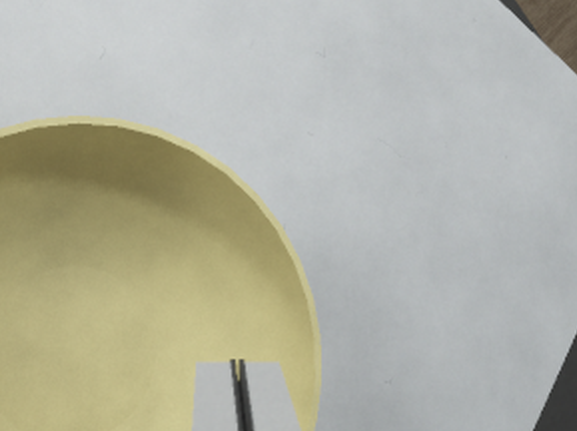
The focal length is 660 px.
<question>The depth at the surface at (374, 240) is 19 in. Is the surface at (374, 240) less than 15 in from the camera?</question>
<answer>no</answer>
